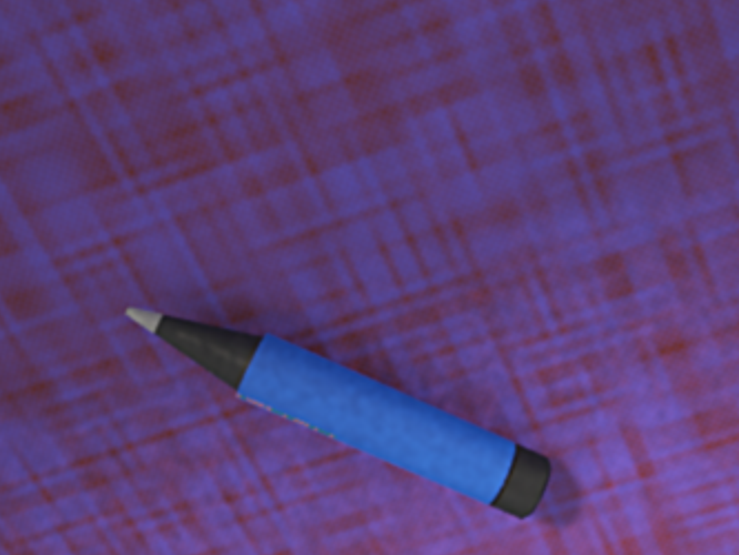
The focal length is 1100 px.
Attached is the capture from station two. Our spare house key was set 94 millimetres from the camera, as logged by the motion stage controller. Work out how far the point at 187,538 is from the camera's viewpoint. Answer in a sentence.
Relative to the camera, the point at 187,538 sits at a depth of 262 millimetres.
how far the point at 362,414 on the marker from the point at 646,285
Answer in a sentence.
Measured in 3D, the distance from the point at 362,414 on the marker to the point at 646,285 is 63 millimetres.
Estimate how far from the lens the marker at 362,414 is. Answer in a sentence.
The marker at 362,414 is at a depth of 225 millimetres.
